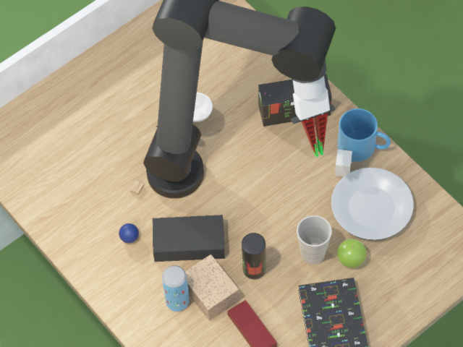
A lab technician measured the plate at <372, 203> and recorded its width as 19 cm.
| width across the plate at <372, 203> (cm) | 19 |
